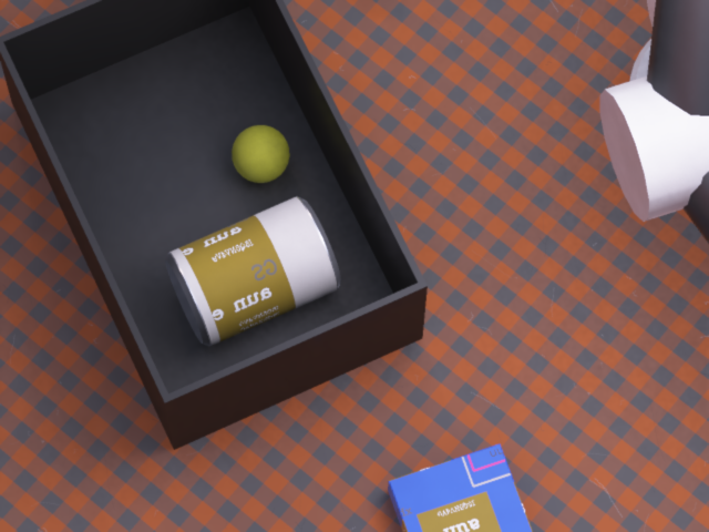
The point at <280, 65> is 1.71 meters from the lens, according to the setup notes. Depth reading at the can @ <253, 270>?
1.61 meters
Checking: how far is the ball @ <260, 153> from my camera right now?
1.66 meters
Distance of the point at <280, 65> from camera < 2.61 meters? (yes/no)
Yes
